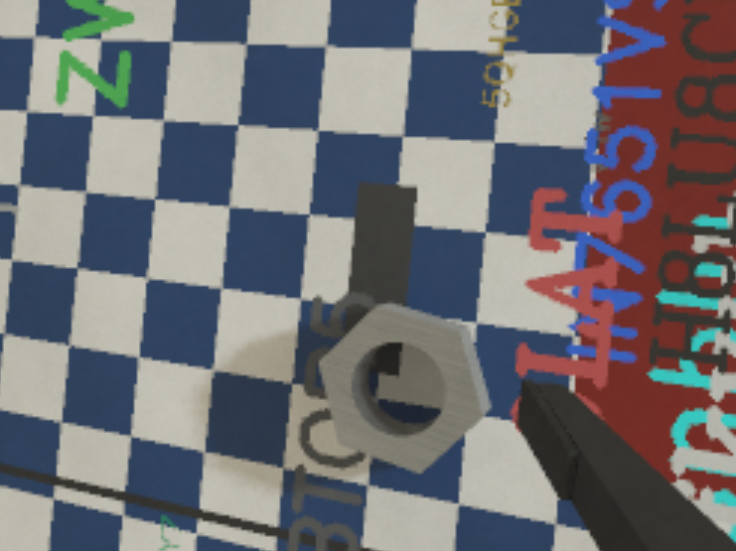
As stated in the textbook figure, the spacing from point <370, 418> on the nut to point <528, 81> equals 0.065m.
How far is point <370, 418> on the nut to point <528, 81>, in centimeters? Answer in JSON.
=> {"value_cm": 6.5}
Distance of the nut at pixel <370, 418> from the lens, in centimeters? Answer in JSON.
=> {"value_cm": 18}
